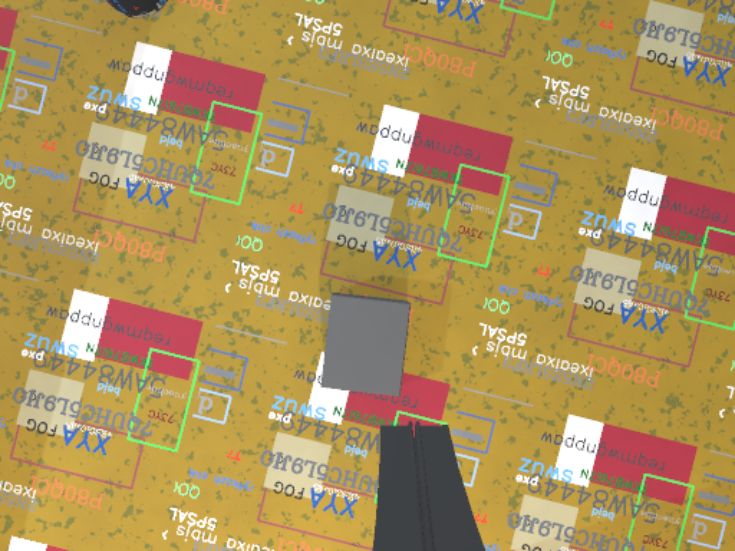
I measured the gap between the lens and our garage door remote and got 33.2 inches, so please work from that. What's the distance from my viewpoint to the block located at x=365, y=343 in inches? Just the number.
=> 14.5
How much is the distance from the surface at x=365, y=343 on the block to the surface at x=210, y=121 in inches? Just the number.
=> 8.3
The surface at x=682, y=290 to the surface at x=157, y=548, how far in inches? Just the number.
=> 18.1
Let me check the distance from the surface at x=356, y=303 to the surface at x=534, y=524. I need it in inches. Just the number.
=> 8.9
